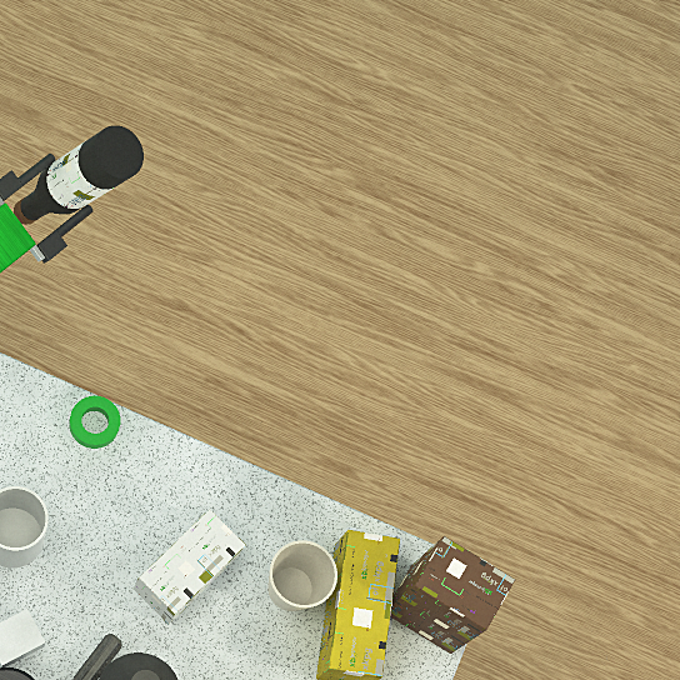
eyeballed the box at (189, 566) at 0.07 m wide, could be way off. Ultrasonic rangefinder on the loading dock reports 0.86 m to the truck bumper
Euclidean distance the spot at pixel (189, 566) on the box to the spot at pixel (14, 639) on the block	0.21 m
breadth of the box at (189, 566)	0.06 m
